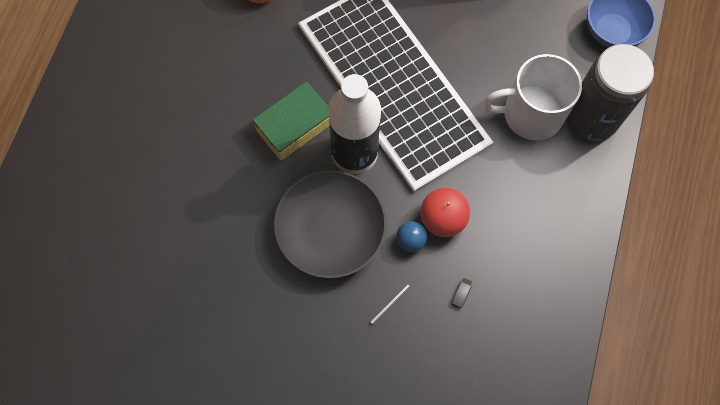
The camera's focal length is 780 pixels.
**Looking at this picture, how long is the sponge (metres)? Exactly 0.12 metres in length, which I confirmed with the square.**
0.12

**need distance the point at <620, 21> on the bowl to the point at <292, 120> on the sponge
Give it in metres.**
0.622

